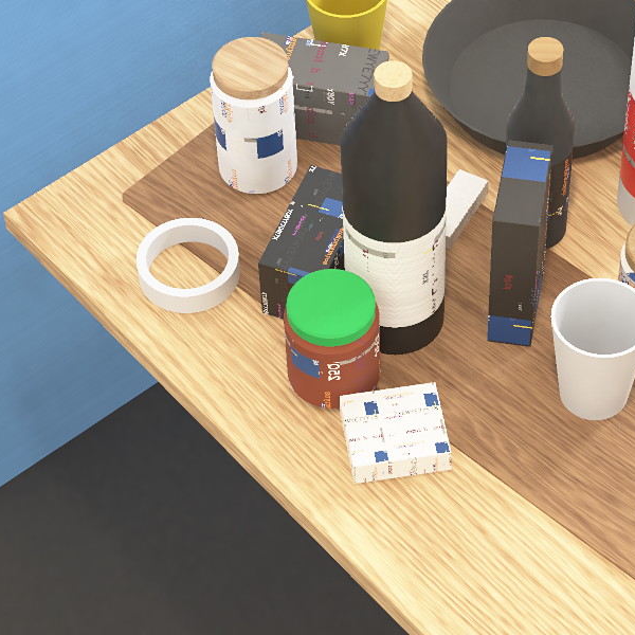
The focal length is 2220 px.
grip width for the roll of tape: 0.09m.
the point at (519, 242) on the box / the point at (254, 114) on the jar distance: 0.29m.
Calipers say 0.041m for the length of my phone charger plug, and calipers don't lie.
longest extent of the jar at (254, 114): 0.15m.
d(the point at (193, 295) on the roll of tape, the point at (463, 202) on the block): 0.27m.
